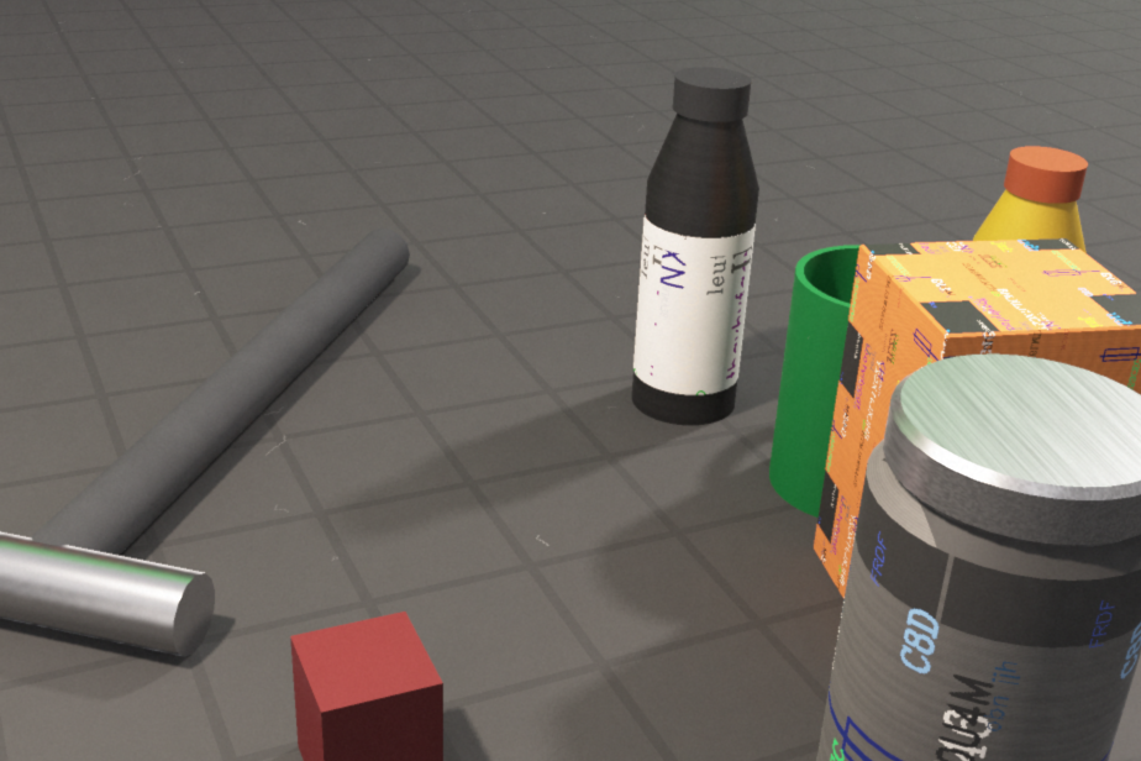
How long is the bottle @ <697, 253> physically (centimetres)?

14.8

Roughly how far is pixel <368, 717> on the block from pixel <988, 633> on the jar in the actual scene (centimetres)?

16.9

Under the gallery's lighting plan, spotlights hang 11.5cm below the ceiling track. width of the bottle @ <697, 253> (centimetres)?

4.5

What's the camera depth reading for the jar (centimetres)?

30.4

